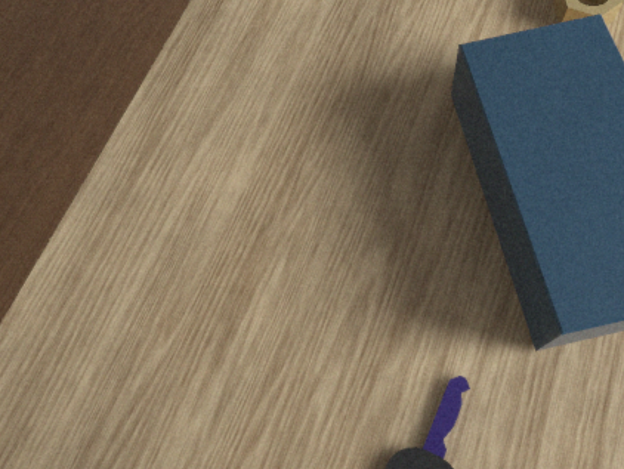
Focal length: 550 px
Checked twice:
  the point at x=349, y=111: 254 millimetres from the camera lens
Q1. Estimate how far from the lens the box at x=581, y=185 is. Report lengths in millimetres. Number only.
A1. 188

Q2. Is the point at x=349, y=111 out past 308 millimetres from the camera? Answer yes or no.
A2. no

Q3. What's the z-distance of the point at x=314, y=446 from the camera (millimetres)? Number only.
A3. 206

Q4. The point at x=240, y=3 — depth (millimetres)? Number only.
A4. 285

